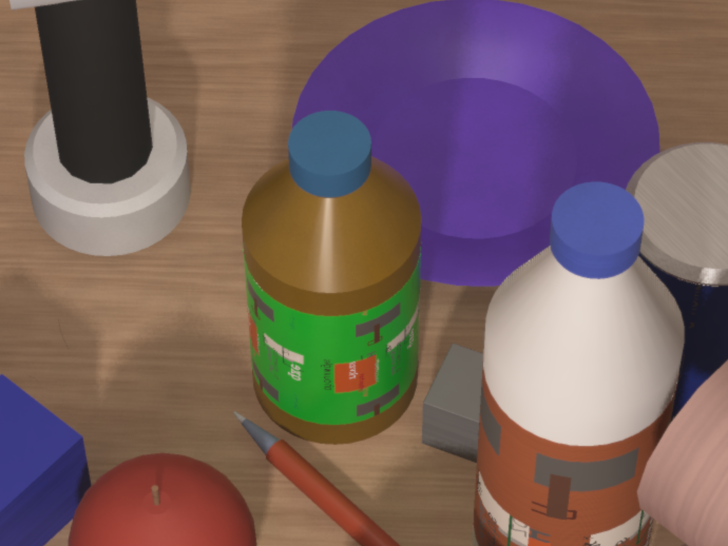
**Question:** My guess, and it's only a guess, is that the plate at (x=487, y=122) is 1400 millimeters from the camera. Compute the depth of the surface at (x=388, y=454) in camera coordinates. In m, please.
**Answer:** 1.029

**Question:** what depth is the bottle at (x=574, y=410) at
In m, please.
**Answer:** 0.866

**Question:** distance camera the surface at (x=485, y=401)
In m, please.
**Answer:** 0.908

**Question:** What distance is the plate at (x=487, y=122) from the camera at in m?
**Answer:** 1.123

